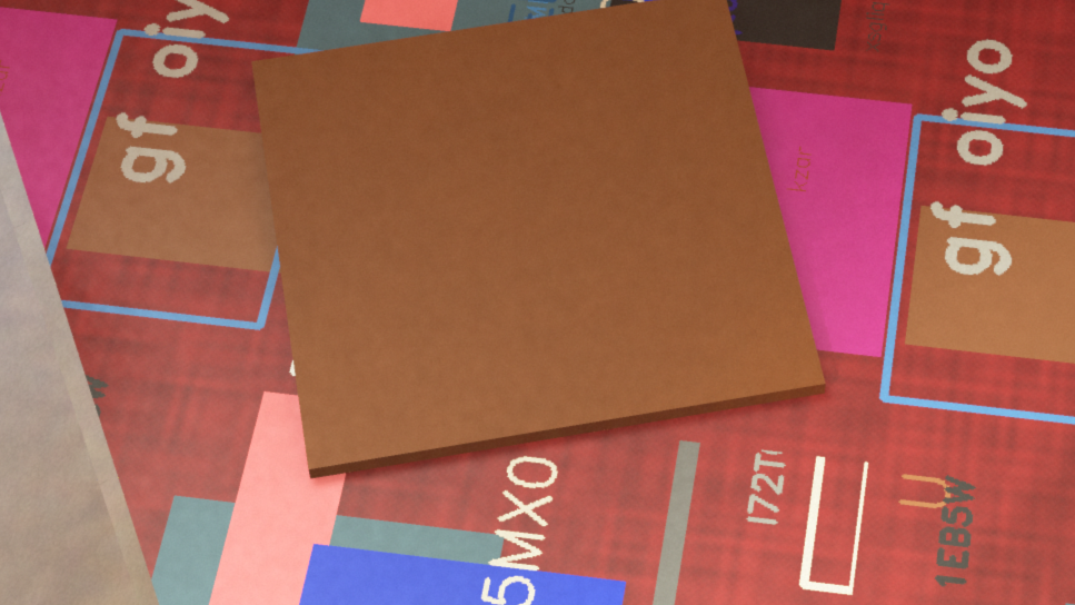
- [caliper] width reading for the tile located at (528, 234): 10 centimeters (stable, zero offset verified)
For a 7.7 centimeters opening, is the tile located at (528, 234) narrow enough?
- No
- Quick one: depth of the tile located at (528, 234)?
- Around 59.4 centimeters
